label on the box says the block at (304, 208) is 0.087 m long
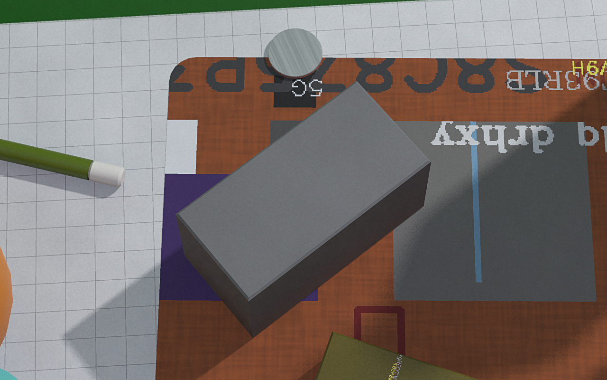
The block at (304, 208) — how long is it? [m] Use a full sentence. Along its longest axis, the block at (304, 208) measures 0.087 m.
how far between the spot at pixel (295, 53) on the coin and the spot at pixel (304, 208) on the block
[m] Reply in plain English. Straight-line distance, the spot at pixel (295, 53) on the coin to the spot at pixel (304, 208) on the block: 0.089 m.
